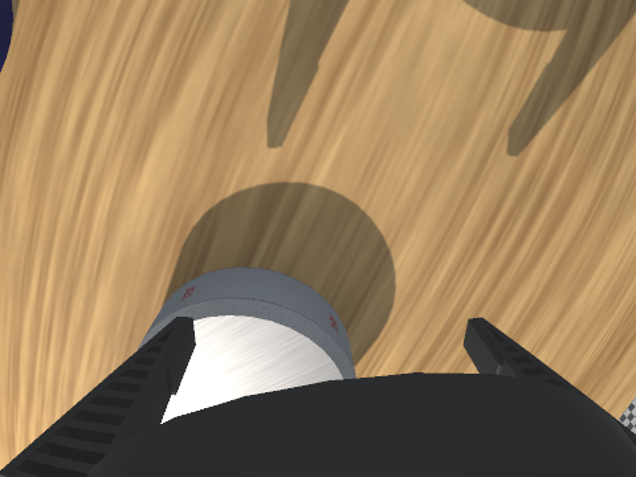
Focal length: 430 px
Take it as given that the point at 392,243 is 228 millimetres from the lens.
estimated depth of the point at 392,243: 228 millimetres.
